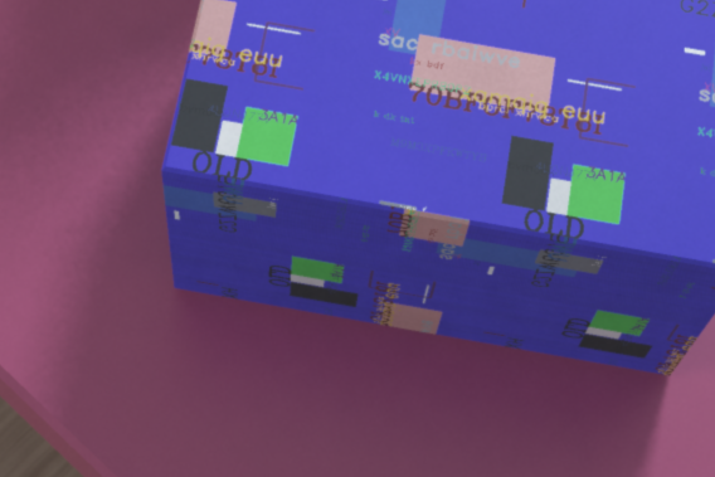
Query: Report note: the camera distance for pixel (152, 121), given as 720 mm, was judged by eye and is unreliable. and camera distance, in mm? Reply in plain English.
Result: Around 431mm.
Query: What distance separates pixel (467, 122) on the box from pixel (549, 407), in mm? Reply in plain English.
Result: Just about 84mm.
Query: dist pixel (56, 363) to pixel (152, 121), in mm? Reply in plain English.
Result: Somewhere around 68mm.
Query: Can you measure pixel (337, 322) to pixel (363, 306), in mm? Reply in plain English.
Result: About 12mm, straight-line.
